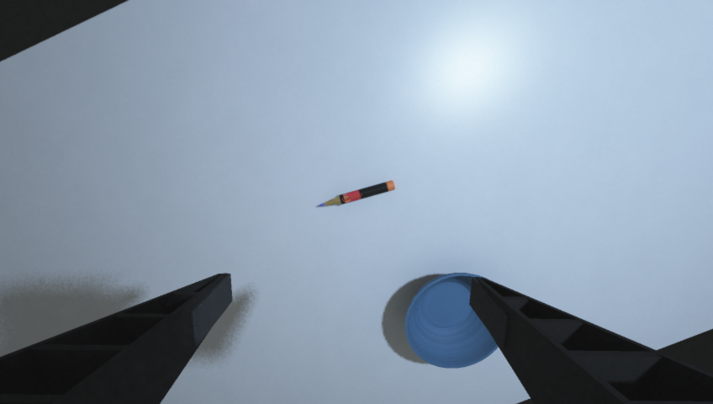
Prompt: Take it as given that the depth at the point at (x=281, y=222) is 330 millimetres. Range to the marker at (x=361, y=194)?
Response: 315 millimetres

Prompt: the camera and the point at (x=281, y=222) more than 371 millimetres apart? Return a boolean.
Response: False

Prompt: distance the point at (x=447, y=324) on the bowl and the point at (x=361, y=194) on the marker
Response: 209 millimetres

